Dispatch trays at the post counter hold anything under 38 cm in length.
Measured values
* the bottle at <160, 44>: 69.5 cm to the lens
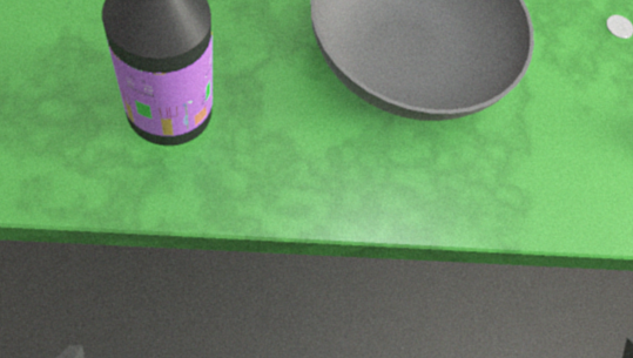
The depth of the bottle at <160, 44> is 69.5 cm.
